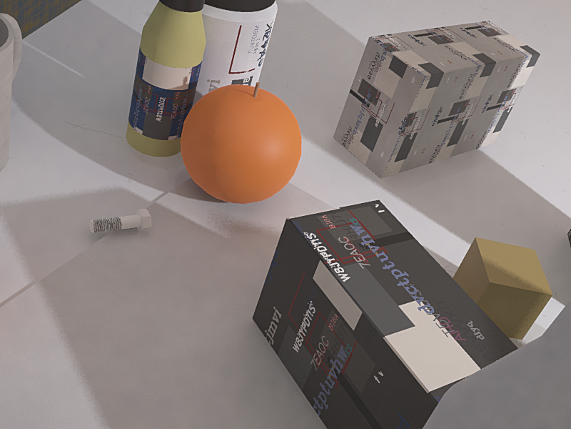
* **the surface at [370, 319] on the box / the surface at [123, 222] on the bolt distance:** 18 cm
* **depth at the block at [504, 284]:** 46 cm
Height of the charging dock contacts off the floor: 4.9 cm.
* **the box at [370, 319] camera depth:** 35 cm
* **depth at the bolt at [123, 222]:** 46 cm
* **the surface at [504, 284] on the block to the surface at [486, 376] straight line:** 24 cm
